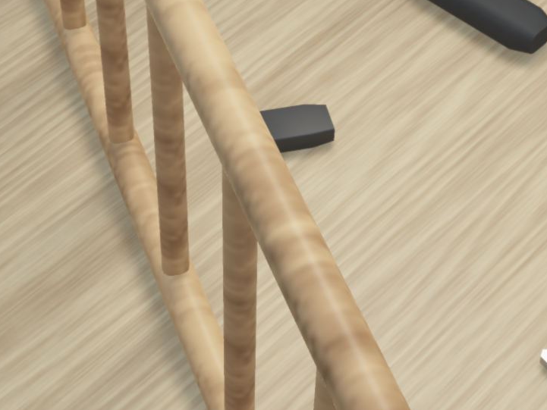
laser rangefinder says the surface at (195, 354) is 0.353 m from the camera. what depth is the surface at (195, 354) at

0.353 m

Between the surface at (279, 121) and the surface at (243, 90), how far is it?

0.14 m

